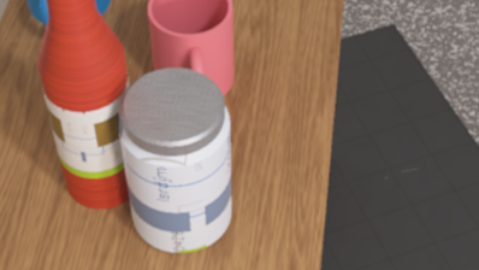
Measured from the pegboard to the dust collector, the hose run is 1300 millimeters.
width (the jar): 73 millimeters
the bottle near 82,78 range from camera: 657 millimeters
